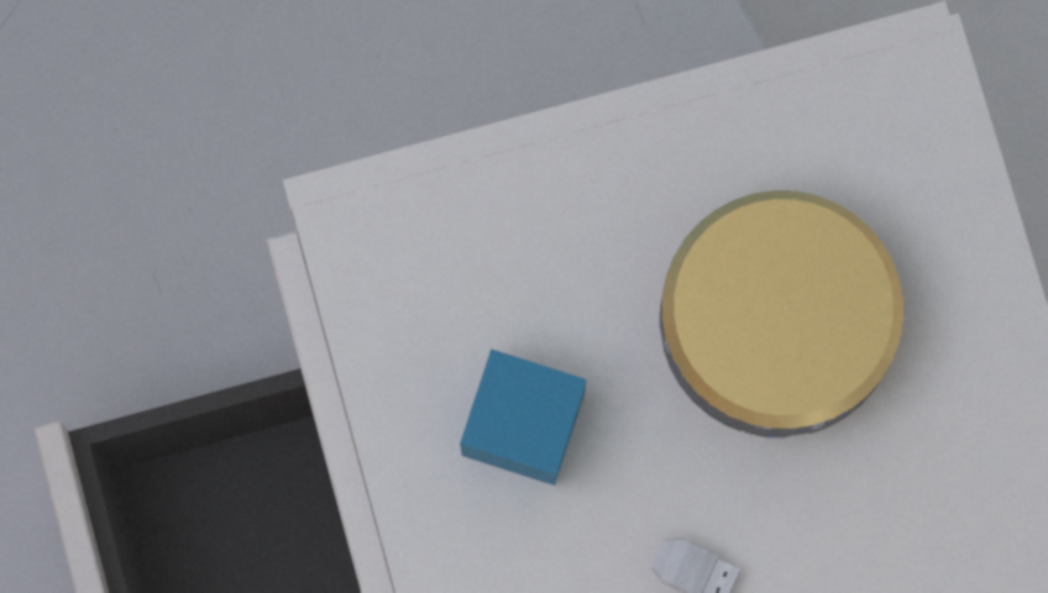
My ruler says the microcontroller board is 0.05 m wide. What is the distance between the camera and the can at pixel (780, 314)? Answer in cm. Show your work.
Real size: about 8.4 cm
Edge pixels: (677, 252), (883, 375)
Size in pixels = sqrt((883 - 677)^2 + (375 - 252)^2) = 240 px
Focal length: about 3680 px
Distance from the camera = focal length * real size / size in pixels = 3680 * 8.4 / 240 = 128.8 cm
